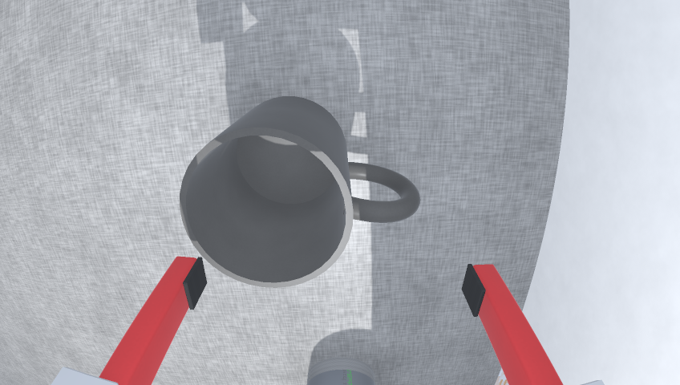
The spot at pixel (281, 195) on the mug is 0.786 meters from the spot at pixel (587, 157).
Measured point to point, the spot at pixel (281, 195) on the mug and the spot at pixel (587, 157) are 0.786 meters apart.
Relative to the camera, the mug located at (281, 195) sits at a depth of 0.28 meters.
